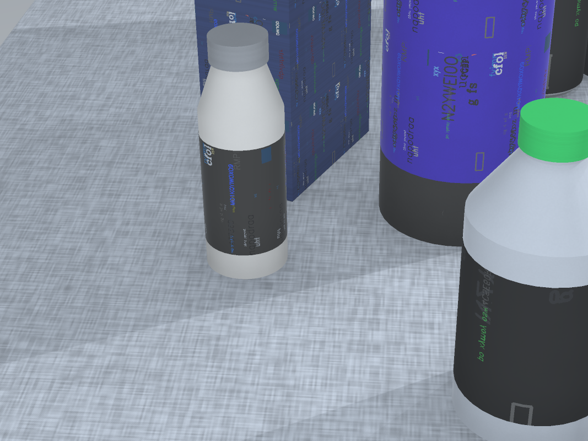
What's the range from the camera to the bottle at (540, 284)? 462 millimetres.
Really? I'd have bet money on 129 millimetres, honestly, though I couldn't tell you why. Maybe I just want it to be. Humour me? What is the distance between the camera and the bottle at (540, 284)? 462 millimetres.
